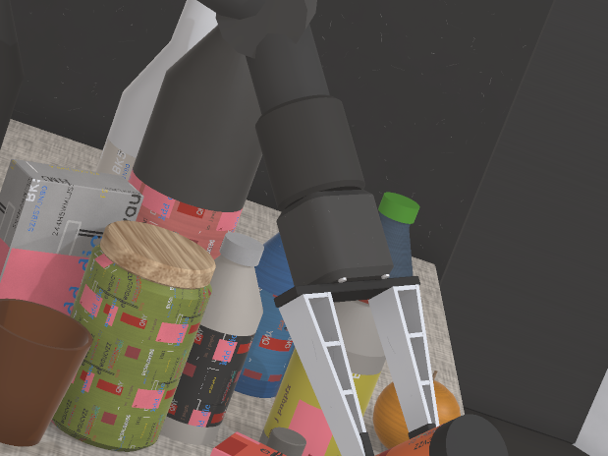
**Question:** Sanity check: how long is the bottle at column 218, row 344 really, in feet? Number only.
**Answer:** 0.5

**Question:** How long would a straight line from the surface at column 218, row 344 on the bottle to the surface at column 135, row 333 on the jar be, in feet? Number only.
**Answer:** 0.3

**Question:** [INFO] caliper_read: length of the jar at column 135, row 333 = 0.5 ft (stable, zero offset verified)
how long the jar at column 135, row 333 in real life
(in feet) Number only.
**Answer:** 0.5

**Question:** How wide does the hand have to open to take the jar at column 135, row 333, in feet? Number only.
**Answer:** 0.3

